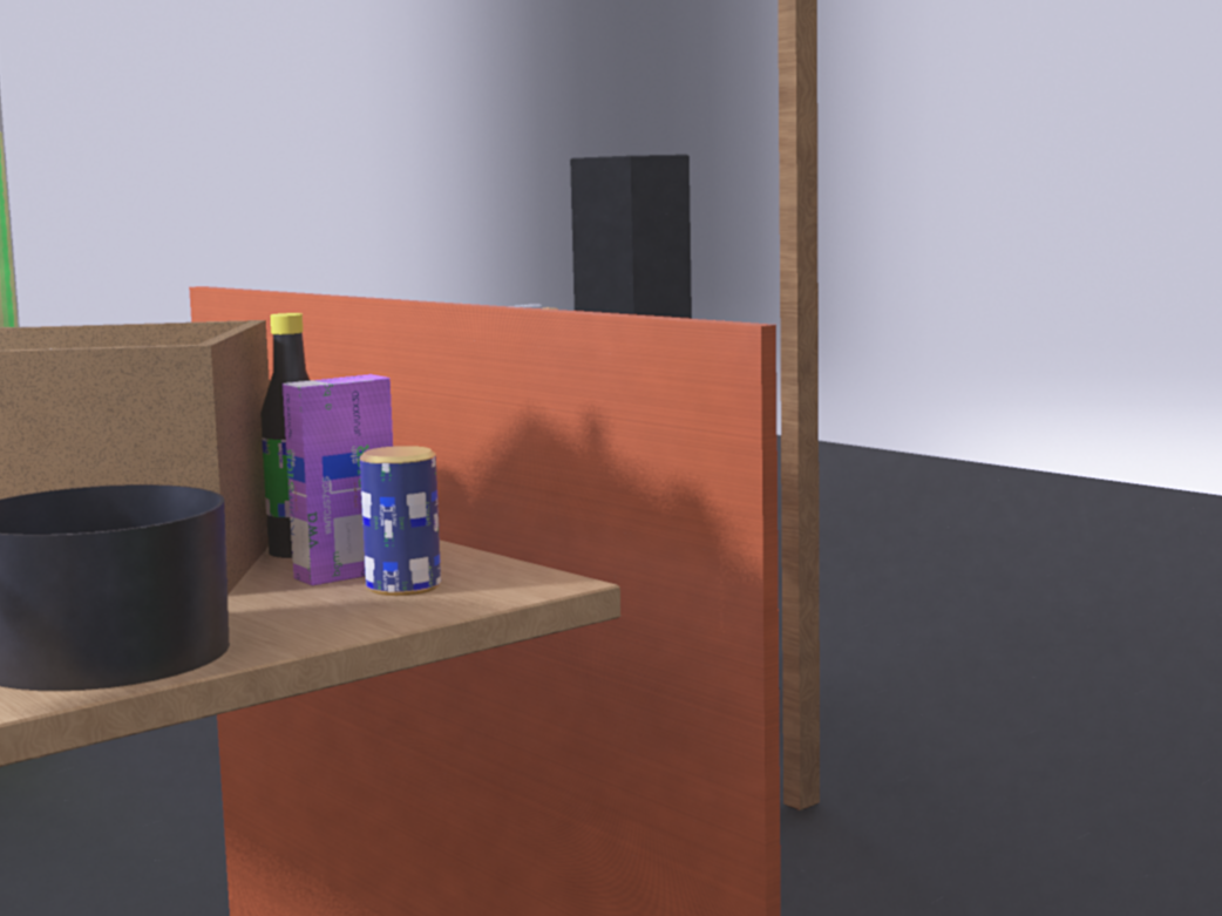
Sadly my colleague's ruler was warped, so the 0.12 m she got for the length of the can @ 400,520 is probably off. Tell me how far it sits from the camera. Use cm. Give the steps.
True span ≈ 12.8 cm
Endpoints: (397, 447), (404, 595)
Apparent span = √((404 − 397)² + (595 − 447)²) = 148 px
Focal length ≈ 1710 px
Distance = focal length × true span ÷ apparent span = 1710 × 12.8 ÷ 148 = 147.9 cm
